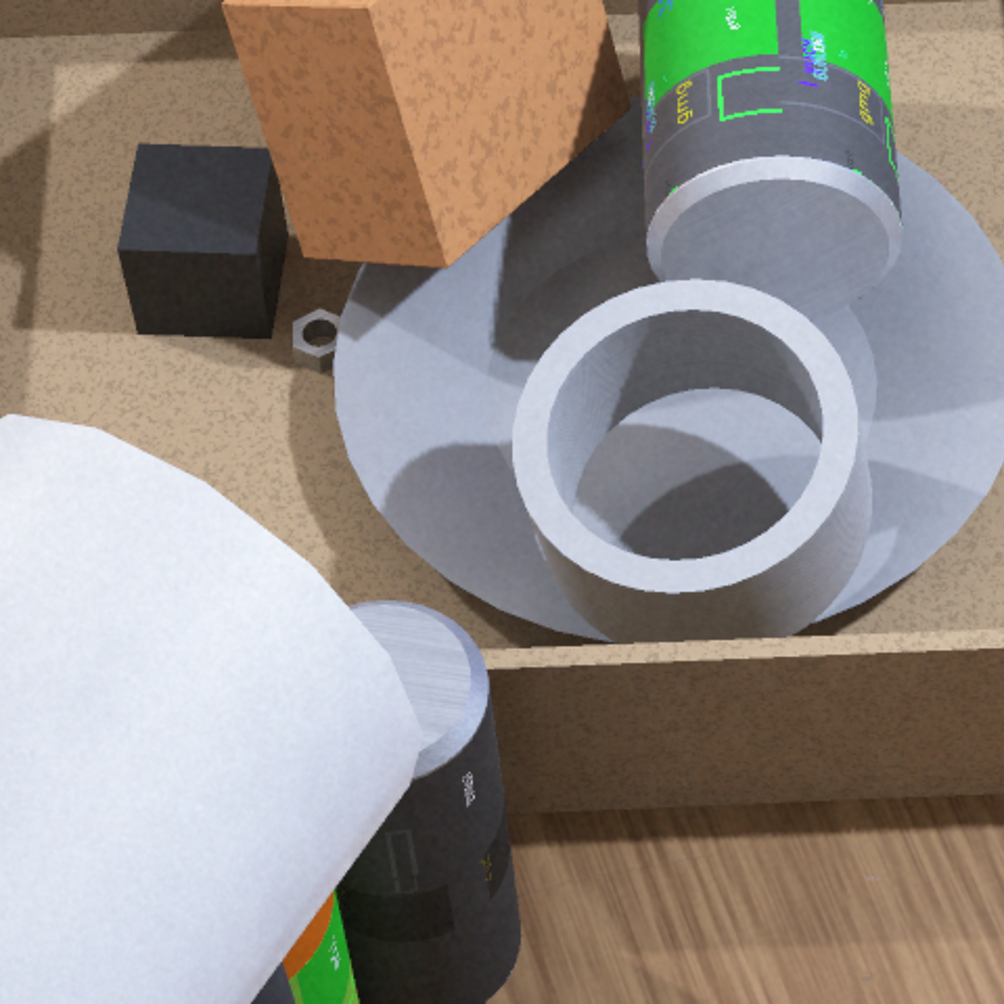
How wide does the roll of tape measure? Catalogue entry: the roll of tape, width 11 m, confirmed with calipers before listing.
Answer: That 11 m doesn't fit this picture. I'd estimate 0.095 m.
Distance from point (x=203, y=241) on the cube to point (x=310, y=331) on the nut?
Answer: 0.046 m.
